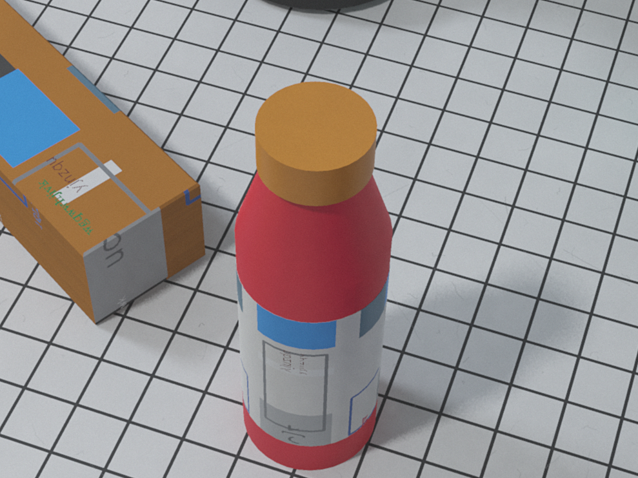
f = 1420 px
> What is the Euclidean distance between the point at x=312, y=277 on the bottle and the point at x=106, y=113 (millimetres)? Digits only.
145
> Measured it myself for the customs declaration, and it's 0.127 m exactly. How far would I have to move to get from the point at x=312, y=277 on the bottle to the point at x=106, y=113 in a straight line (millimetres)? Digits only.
127
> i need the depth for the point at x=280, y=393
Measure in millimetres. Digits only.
357
